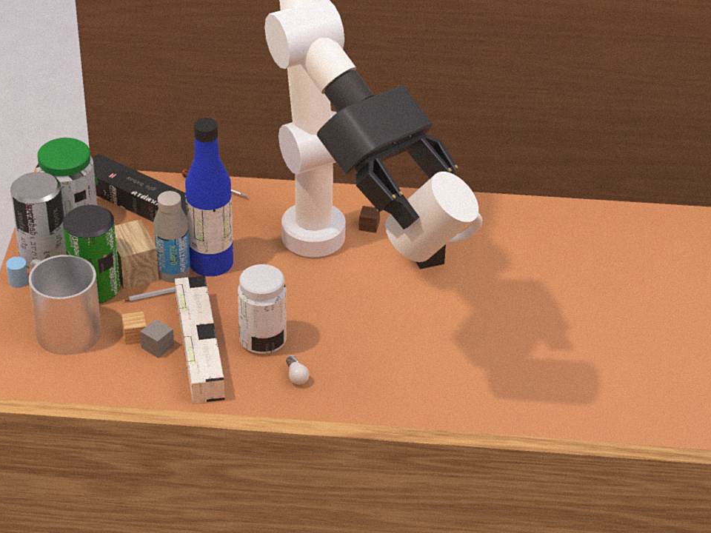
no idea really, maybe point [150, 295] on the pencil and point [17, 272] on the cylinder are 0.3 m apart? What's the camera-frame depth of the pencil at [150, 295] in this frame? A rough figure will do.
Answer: 2.4 m
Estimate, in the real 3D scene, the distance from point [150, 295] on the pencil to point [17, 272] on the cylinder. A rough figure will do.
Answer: 0.2 m
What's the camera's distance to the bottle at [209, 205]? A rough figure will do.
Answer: 2.3 m
